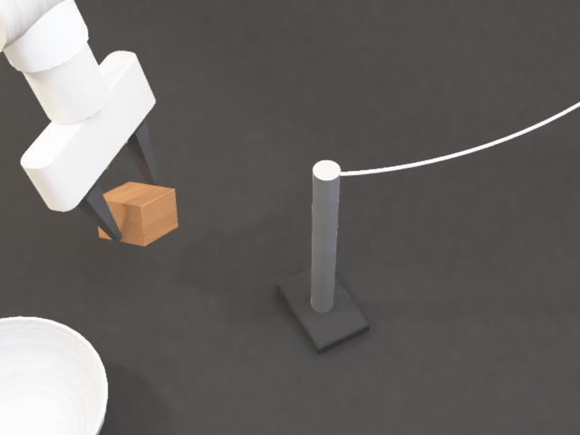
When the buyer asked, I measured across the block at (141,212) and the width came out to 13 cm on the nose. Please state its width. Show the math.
Physical span ≈ 13.0 cm (from the question)
There's nothing to calculate: the width is 13.0 cm.
